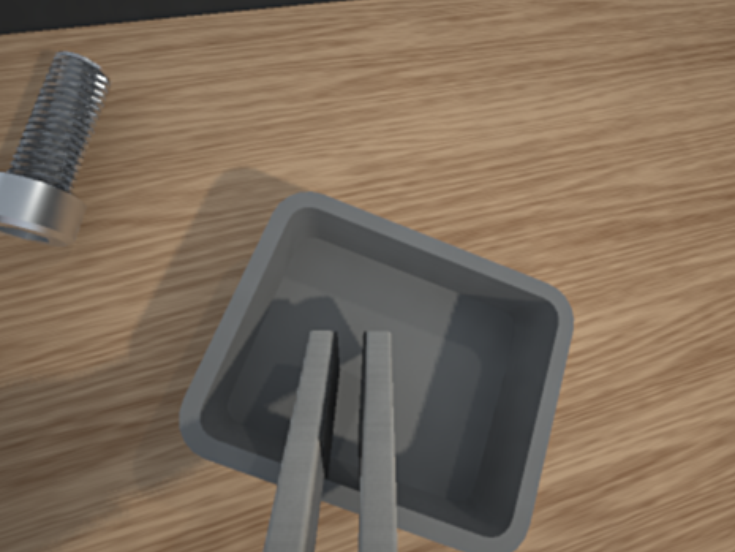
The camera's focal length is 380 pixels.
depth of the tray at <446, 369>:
16 cm
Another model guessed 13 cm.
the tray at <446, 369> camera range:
16 cm
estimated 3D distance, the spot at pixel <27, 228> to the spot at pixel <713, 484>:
30 cm
